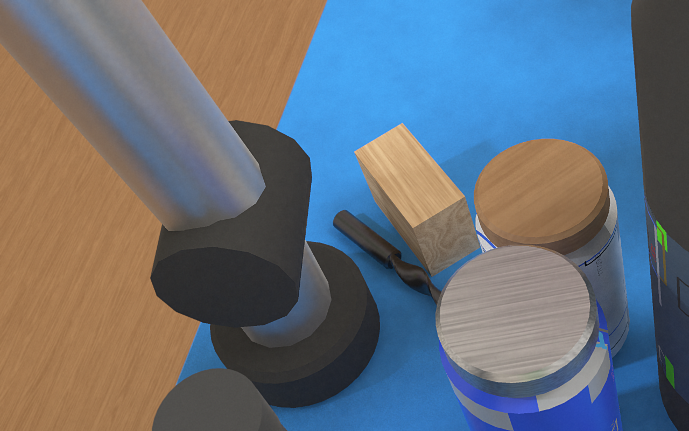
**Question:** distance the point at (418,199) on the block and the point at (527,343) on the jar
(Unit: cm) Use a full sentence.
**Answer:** In the real scene, the point at (418,199) on the block and the point at (527,343) on the jar are separated by 19.2 cm, point to point.

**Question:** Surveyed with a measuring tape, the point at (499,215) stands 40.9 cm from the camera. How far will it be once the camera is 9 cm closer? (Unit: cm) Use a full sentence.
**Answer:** That would be 31.9 cm.

